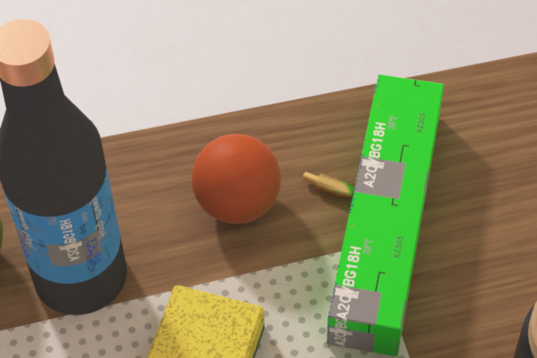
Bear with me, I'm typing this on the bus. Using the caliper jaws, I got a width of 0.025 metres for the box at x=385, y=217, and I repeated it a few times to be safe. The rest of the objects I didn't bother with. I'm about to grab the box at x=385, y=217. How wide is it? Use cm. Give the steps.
Actual span = 2.5 cm (your figure)
No estimate is needed, so the answer is 2.5 cm.
